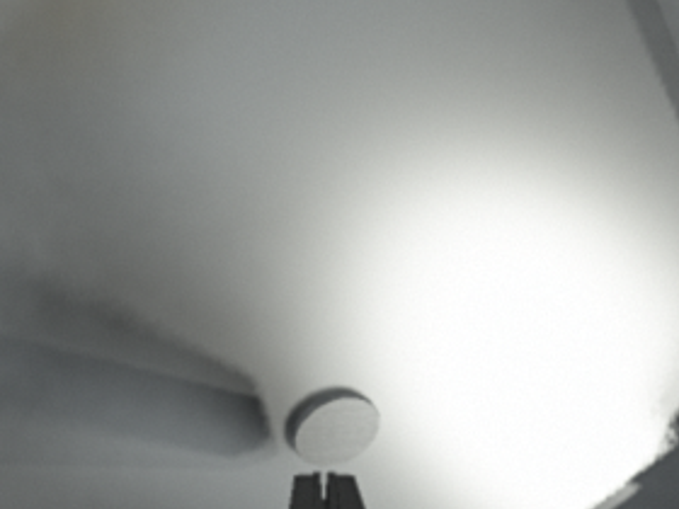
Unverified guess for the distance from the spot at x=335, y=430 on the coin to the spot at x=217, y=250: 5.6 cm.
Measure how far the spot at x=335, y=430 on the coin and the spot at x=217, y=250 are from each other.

about 5 cm

